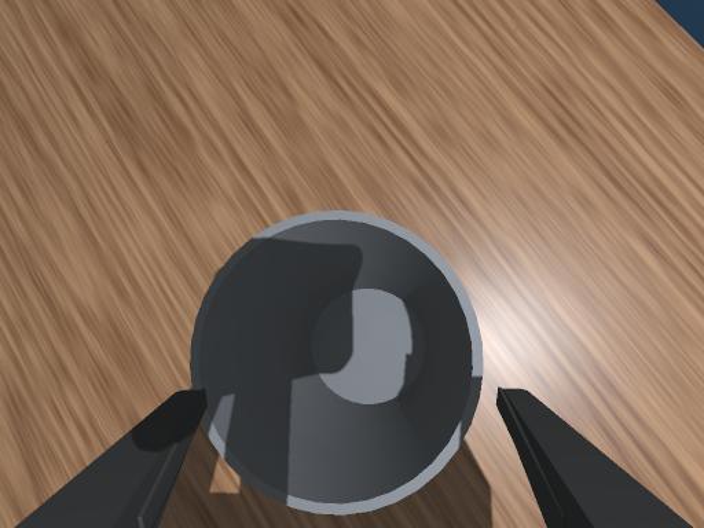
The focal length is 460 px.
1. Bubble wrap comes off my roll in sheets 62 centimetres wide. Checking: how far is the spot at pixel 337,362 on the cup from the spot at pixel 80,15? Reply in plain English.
26.9 centimetres or so.
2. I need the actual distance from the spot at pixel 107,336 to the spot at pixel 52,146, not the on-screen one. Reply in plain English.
Looks like 12.3 centimetres.
